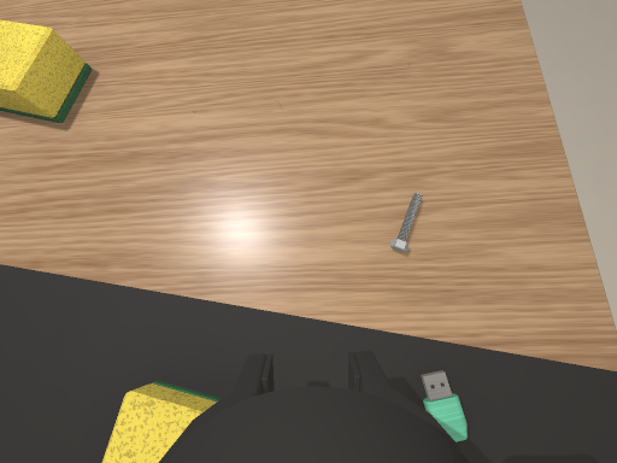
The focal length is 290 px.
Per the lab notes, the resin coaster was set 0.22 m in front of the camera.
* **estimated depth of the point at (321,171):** 0.202 m
